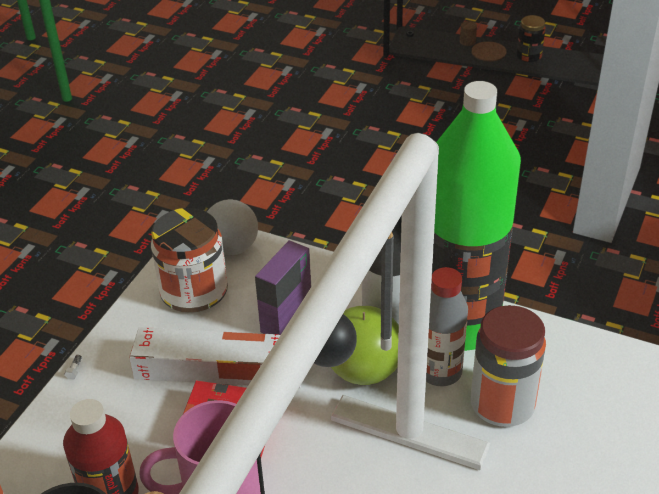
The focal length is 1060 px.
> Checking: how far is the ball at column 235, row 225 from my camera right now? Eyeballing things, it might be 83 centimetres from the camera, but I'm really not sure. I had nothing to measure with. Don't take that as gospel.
123.7 centimetres
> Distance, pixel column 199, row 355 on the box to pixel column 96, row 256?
149 centimetres
